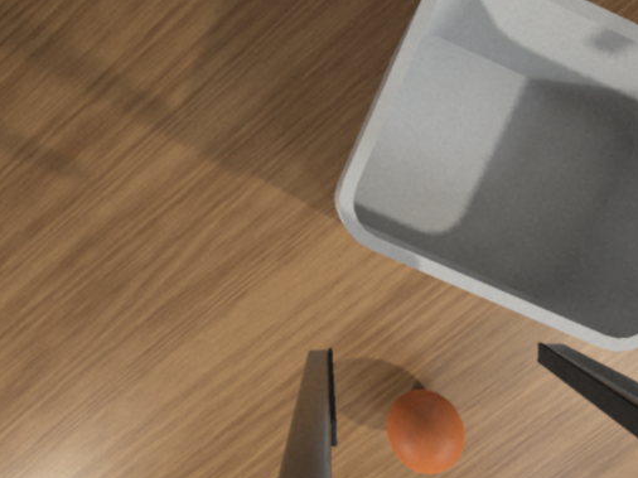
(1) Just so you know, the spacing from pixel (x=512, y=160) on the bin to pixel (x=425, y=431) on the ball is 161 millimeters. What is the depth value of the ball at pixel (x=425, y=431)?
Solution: around 206 millimeters
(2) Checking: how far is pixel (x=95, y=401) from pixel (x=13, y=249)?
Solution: around 110 millimeters
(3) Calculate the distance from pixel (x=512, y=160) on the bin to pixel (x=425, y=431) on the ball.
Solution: 161 millimeters
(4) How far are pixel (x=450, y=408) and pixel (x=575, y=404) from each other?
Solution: around 95 millimeters
